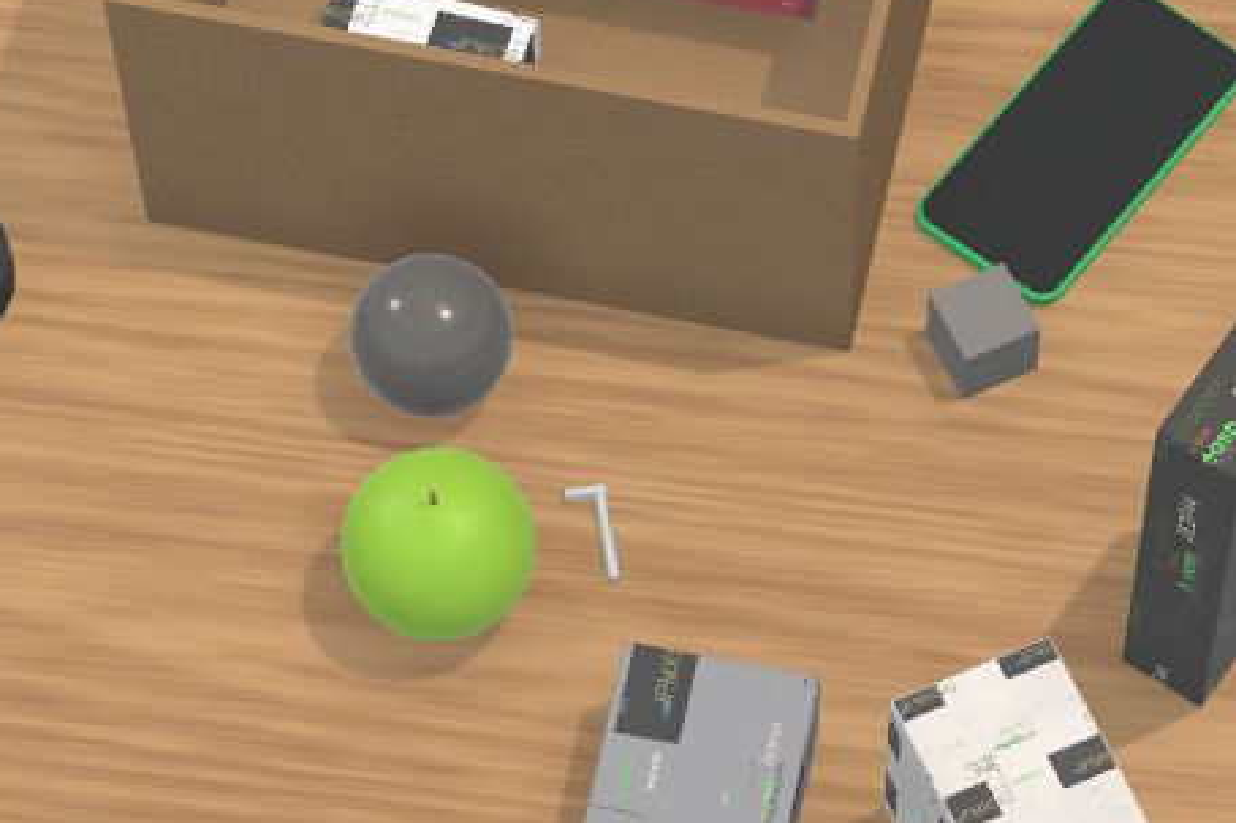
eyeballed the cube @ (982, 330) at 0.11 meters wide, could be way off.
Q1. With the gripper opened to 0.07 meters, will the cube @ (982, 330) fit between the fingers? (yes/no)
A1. yes

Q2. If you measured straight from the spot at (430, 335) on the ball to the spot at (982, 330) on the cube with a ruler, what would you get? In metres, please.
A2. 0.23

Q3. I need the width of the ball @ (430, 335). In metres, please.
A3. 0.06

